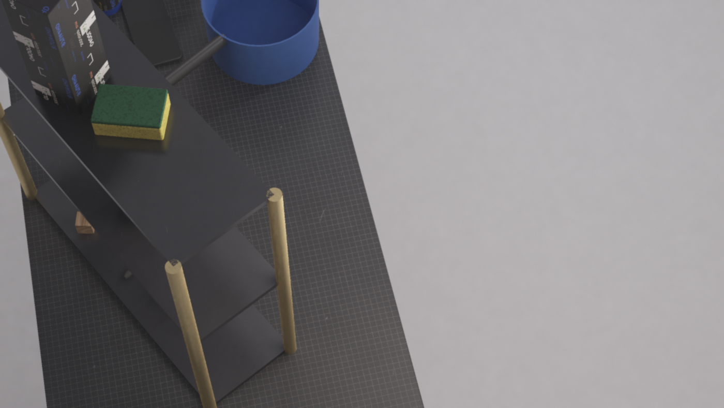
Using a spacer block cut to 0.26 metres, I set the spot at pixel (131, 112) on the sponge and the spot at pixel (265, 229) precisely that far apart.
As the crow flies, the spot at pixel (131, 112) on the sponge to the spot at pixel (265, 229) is 0.26 metres.
